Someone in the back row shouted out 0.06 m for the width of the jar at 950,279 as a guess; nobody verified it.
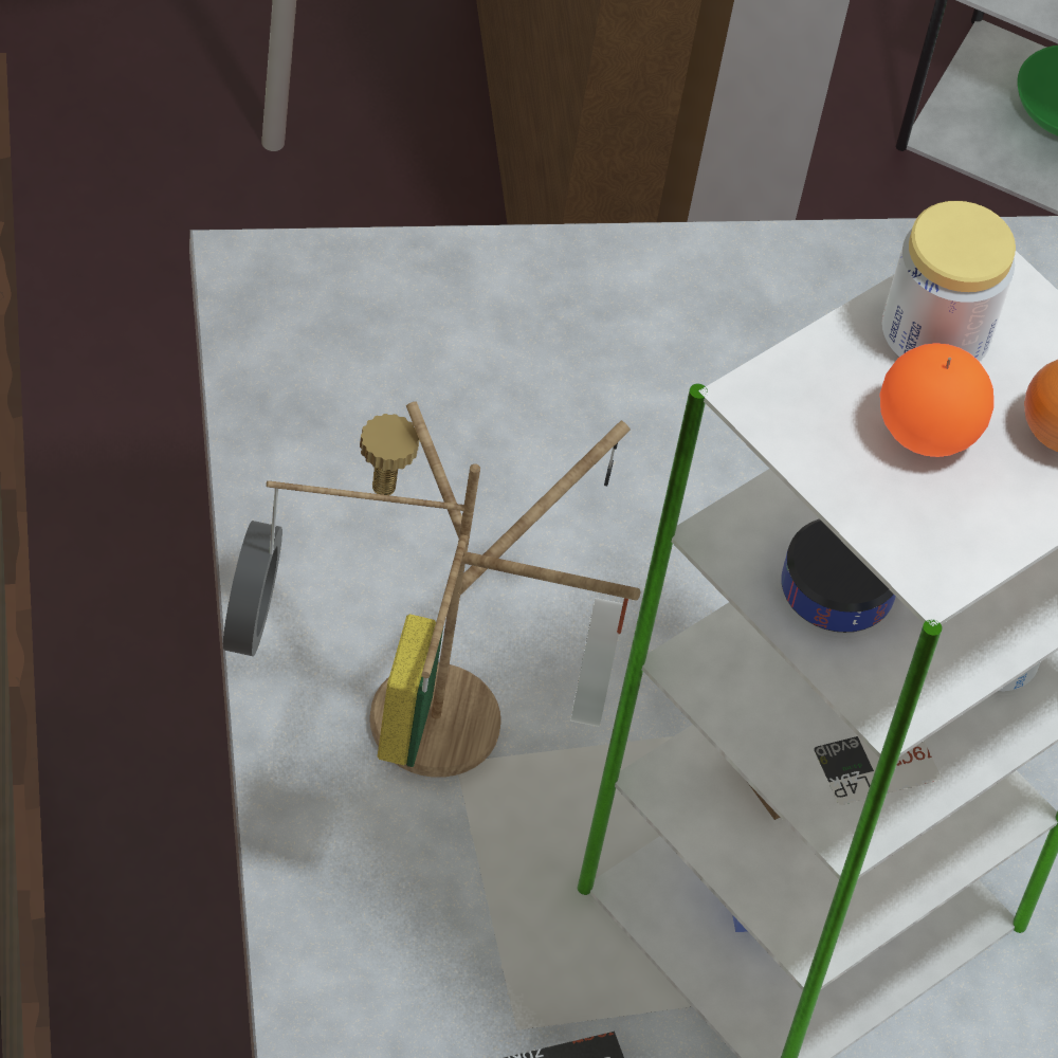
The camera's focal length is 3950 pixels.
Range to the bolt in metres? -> 3.2
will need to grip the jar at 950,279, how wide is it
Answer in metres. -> 0.08
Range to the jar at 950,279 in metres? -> 2.72
